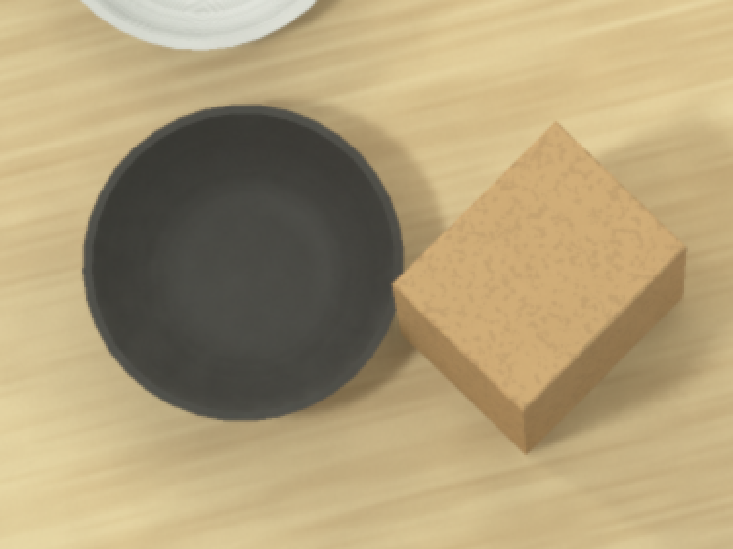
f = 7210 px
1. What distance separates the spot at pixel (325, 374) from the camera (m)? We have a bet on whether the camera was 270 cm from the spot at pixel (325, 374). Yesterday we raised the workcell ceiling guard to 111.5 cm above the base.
2.24 metres.
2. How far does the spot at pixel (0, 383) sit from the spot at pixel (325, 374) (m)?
0.1 metres.
